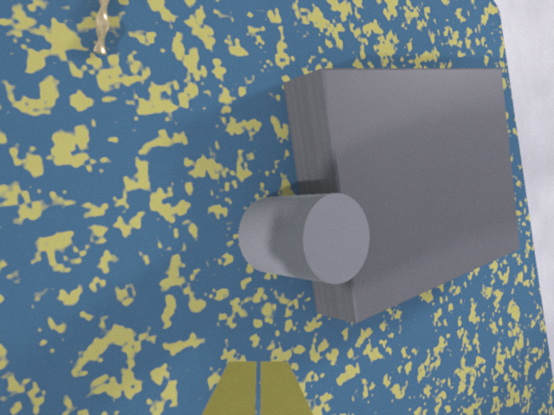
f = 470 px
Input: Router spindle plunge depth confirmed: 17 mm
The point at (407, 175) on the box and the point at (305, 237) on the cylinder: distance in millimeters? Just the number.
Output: 74
